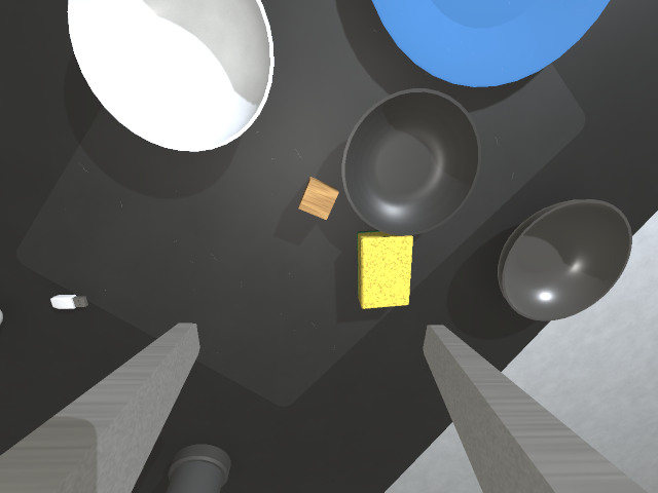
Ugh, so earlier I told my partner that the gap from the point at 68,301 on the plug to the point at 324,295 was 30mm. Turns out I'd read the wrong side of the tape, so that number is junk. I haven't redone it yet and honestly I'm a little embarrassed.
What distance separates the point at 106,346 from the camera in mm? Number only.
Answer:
367
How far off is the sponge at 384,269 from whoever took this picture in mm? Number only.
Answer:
325
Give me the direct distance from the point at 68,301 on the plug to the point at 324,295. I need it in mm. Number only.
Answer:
301
